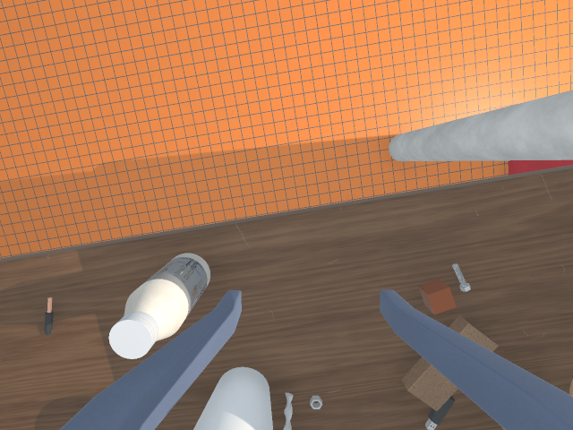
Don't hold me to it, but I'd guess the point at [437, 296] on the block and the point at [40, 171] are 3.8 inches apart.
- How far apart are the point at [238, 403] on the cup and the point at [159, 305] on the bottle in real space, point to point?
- 5.4 inches
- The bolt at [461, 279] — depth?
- 13.5 inches
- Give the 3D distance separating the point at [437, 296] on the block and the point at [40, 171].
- 48.9 inches
